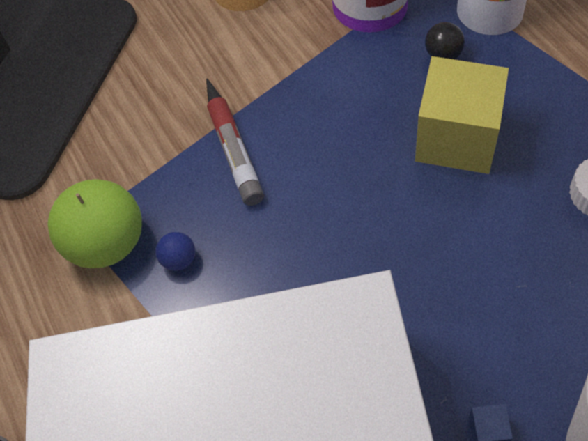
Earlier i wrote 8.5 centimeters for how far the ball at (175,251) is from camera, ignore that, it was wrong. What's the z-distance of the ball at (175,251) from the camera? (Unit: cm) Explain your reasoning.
Physical size: about 2.7 cm
Endpoints: (161, 265), (189, 237)
Size in pixels = sqrt((189 - 161)^2 + (265 - 237)^2) = 40 px
Focal length: about 750 px
Distance = focal length * physical size / size in pixels = 750 * 2.7 / 40 = 50.6 cm
